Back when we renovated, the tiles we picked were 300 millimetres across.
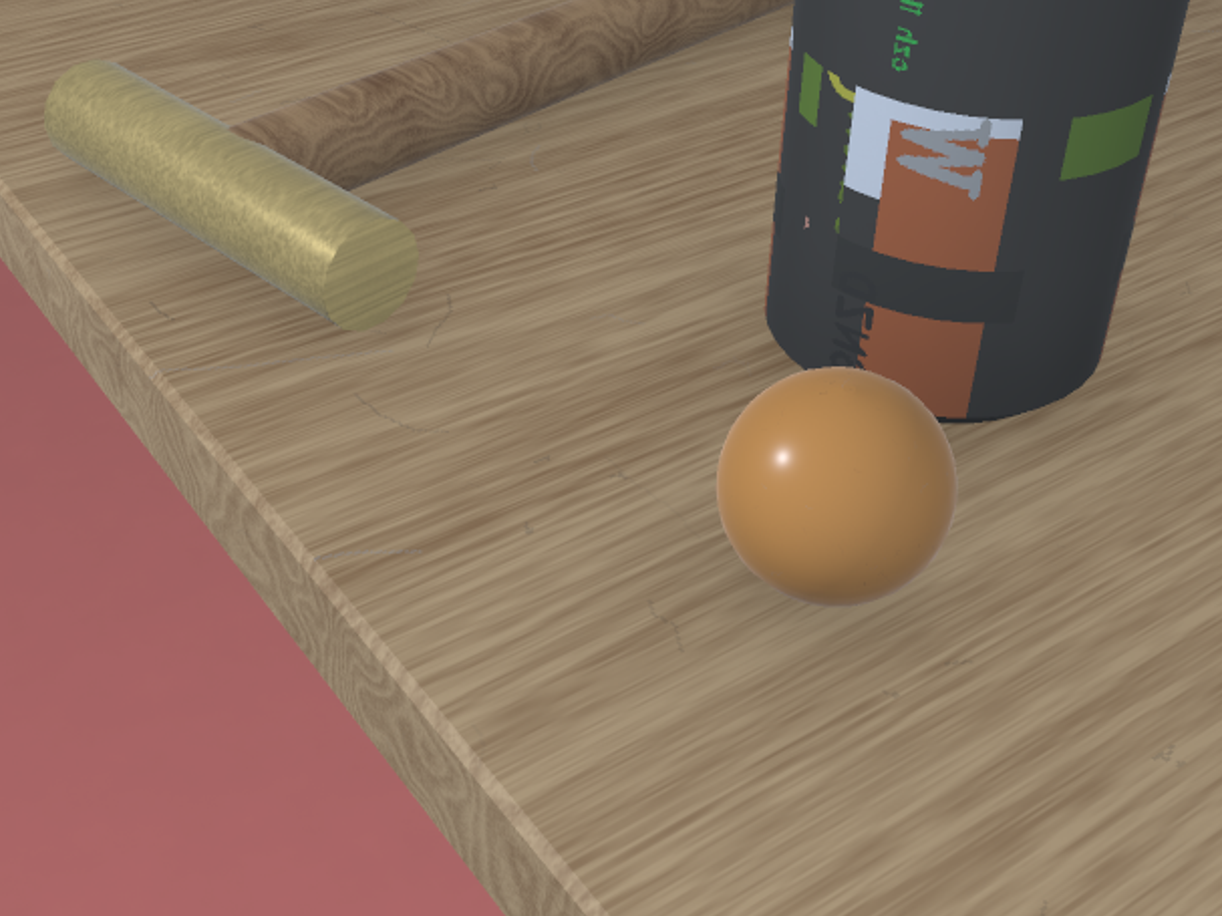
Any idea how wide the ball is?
Looks like 41 millimetres.
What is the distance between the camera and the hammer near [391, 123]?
It's 405 millimetres away.
